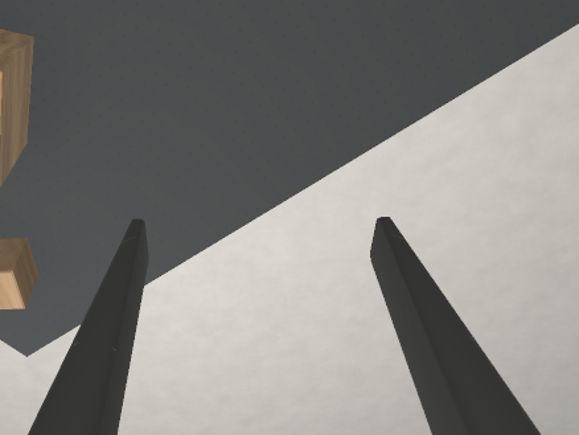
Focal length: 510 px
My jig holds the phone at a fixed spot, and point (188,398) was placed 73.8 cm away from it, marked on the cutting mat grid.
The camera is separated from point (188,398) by 73.8 cm.
